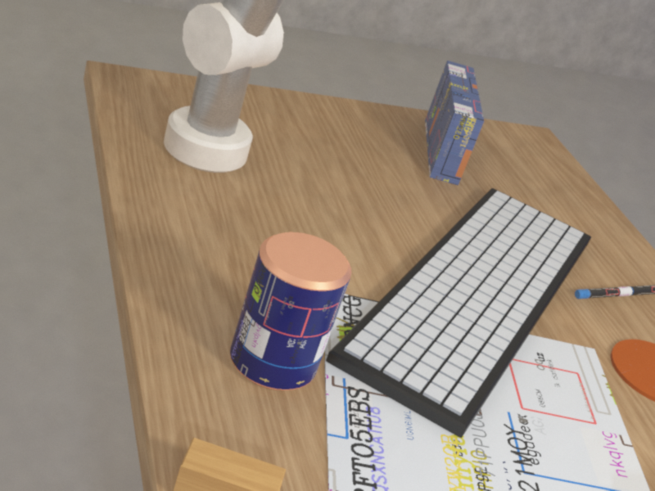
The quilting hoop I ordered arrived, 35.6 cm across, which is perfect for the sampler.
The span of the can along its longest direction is 12.6 cm.
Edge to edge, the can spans 7.2 cm.
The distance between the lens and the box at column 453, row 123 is 117.2 cm.
